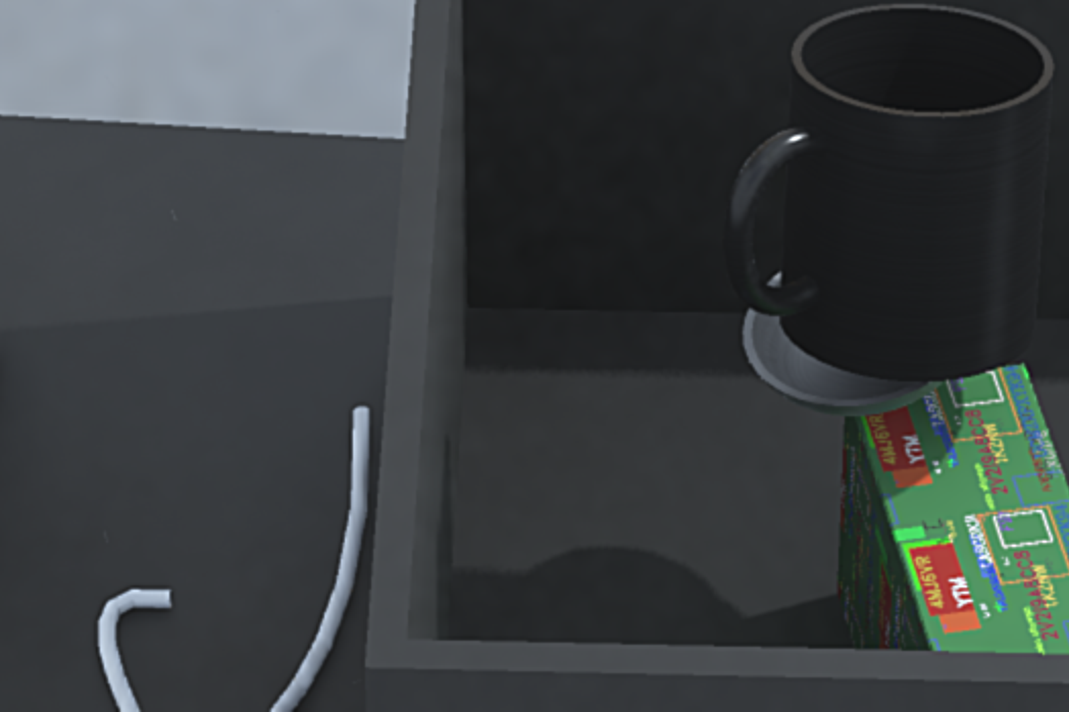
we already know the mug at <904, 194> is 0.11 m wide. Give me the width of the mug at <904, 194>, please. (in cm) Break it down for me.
True size ≈ 11.0 cm (from the question)
So the width is 11.0 cm.
